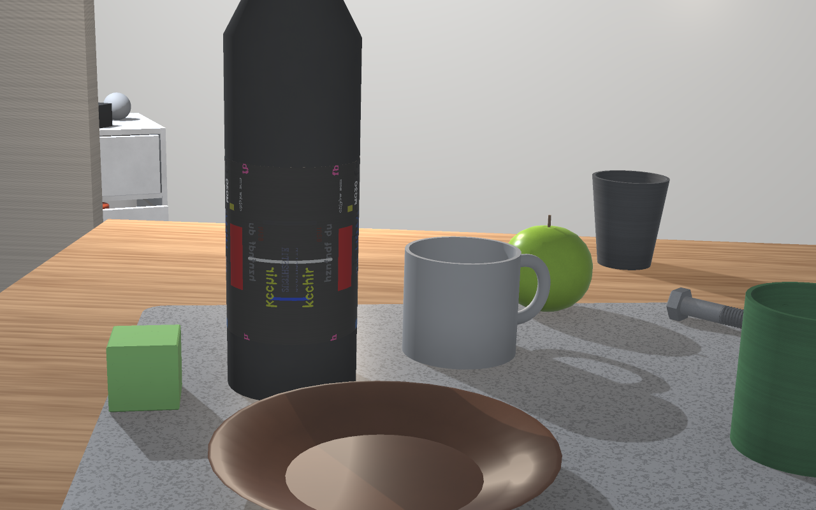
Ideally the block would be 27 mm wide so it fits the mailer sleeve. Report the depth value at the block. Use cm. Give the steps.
Real size ≈ 4.5 cm
Edge pixels: (107, 369), (181, 367)
Apparent size = √((181 − 107)² + (369 − 367)²) = 74 px
Focal length ≈ 1080 px
Distance = focal length × real size ÷ apparent size = 1080 × 4.5 ÷ 74 = 65.7 cm
